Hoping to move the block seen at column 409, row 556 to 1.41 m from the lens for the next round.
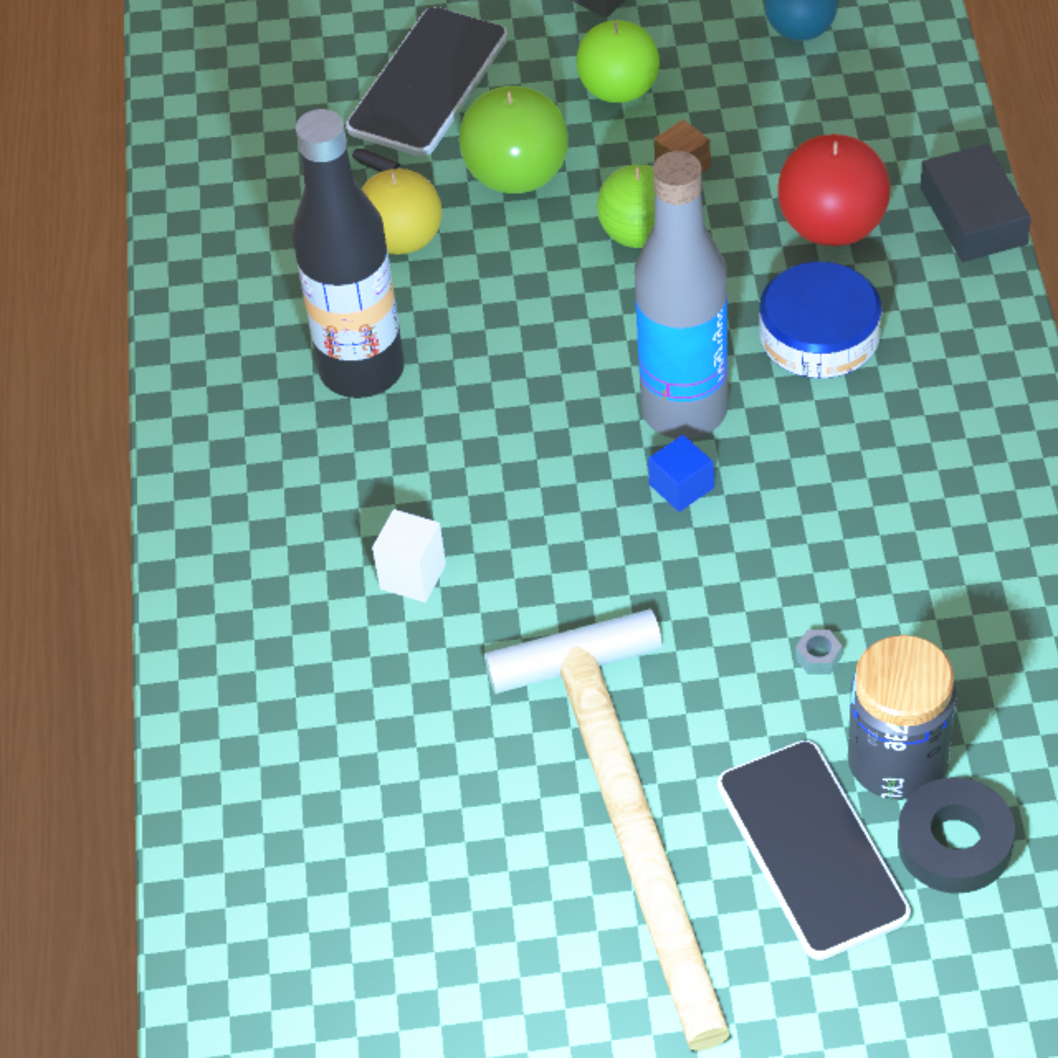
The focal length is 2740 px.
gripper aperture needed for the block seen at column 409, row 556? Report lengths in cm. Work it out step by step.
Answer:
Distance: about 176.7 cm
Edge pixels: (373, 545), (443, 566)
Span in pixels = sqrt((443 - 373)^2 + (566 - 545)^2) = 73 px
True span = distance * span in pixels / focal length = 176.7 * 73 / 2740 = 4.7 cm
